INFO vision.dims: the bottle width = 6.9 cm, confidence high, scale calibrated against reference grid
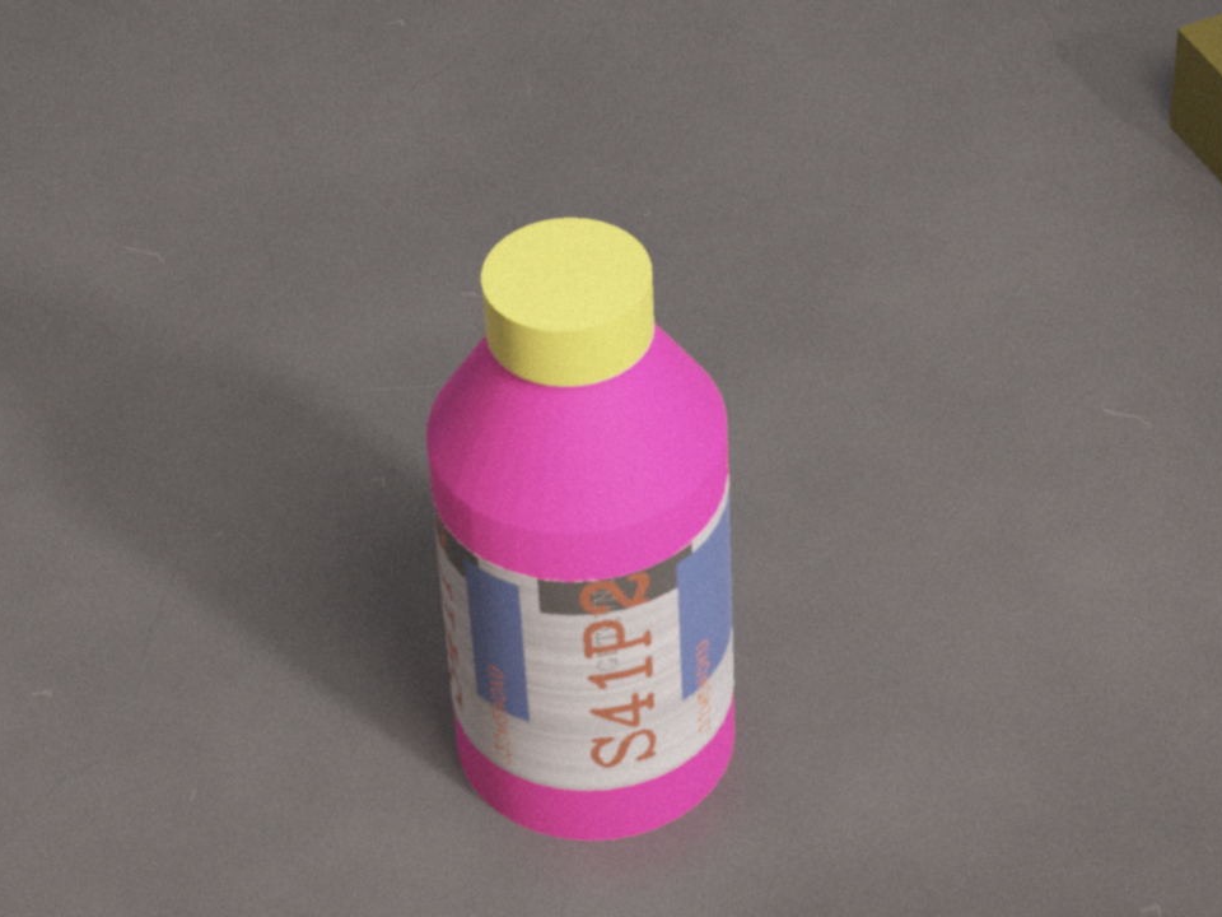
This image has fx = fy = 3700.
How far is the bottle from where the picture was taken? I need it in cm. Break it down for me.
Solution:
Physical size = 6.9 cm, as given
Edge pixels: (435, 535), (728, 523)
Apparent size = sqrt((728 - 435)^2 + (535 - 523)^2) = 293 px
Distance from the camera = focal length * physical size / apparent size = 3700 * 6.9 / 293 = 87.1 cm
